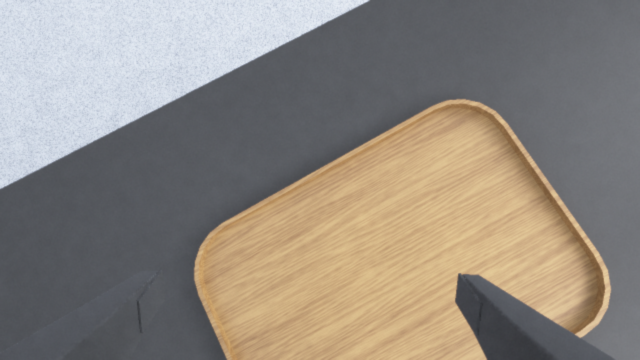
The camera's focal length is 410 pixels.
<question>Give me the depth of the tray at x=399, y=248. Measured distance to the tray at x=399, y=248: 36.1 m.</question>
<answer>About 36.1 cm, going by the photo. Is 36.1 m a typo?</answer>
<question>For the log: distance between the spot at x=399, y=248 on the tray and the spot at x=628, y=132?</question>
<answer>Approximately 22.4 cm.</answer>
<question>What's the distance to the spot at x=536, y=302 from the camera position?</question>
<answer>I'd estimate 34 cm.</answer>
